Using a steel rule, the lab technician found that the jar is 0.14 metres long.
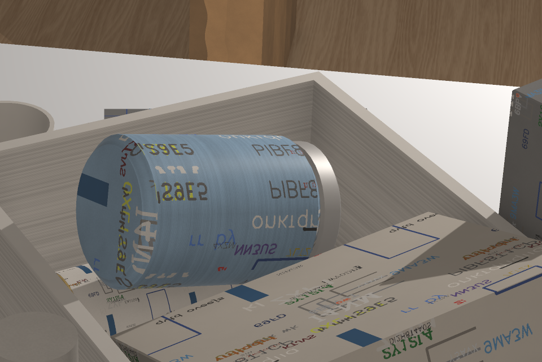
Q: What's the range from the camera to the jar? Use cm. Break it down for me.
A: Real size = 14.0 cm (from the question)
Edges: (76, 211), (340, 211)
Size in the image = 340 - 76 = 264 px
Focal length ≈ 1910 px
Distance from the camera = focal length * real size / size in the image = 1910 * 14.0 / 264 = 101.3 cm
